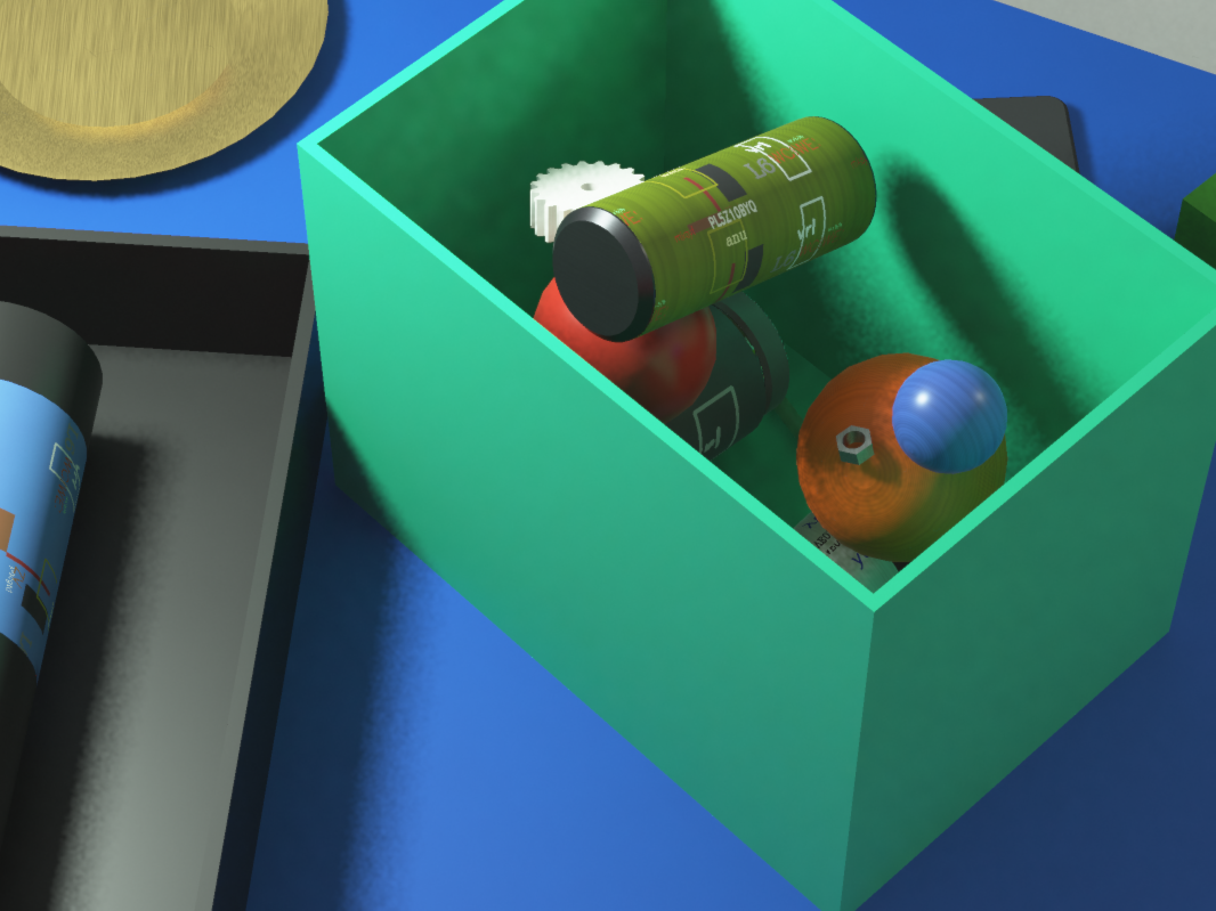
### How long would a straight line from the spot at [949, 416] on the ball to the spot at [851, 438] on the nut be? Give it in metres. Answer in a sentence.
The distance is about 0.06 m.

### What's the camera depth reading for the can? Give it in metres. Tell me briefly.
Depth: 1.23 m.

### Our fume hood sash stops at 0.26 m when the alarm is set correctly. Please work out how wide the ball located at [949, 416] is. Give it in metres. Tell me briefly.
Looks like 0.04 m.

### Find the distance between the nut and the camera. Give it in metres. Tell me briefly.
Maybe 1.26 m.

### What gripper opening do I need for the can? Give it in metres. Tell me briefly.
0.05 m, roughly.

